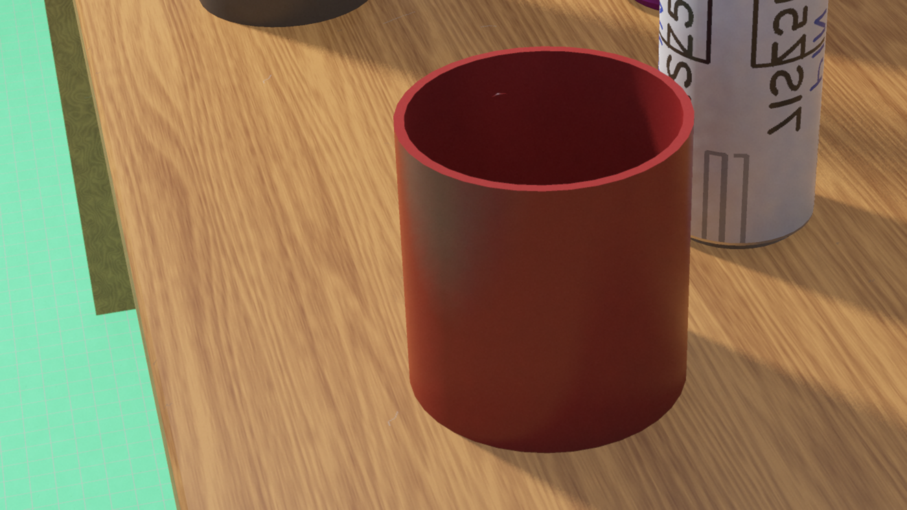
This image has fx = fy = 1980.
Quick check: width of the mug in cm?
8.2

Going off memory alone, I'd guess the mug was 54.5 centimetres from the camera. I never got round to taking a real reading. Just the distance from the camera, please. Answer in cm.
53.6

